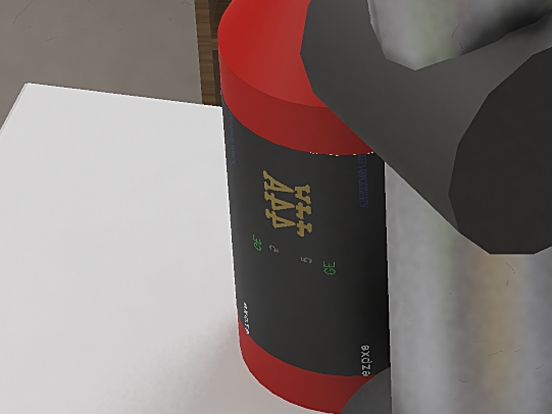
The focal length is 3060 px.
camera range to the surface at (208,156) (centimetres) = 96.4
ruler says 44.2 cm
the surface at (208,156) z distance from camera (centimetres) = 44.2
